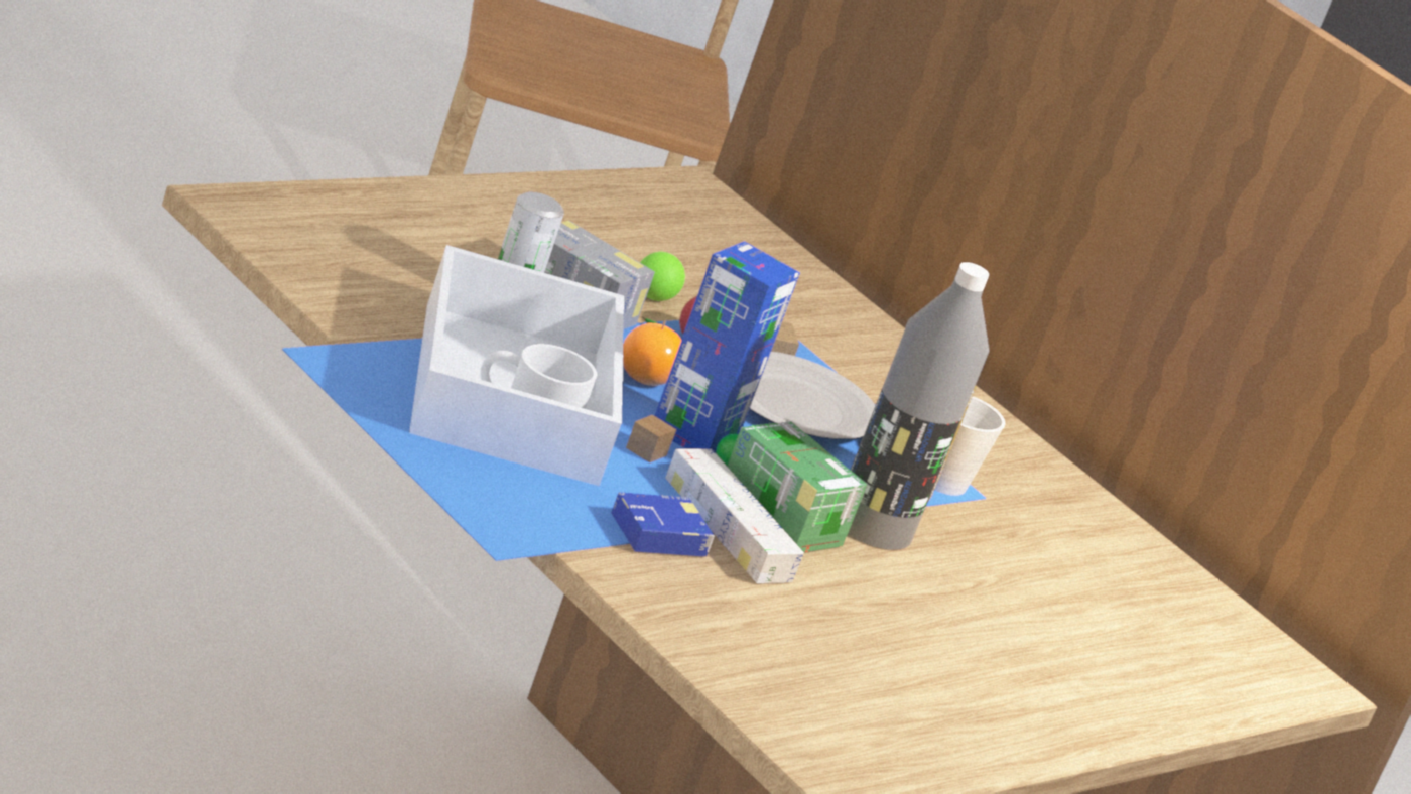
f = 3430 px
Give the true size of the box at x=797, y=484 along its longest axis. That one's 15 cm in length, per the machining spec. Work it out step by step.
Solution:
True size = 15.0 cm, as given
So the length is 15.0 cm.
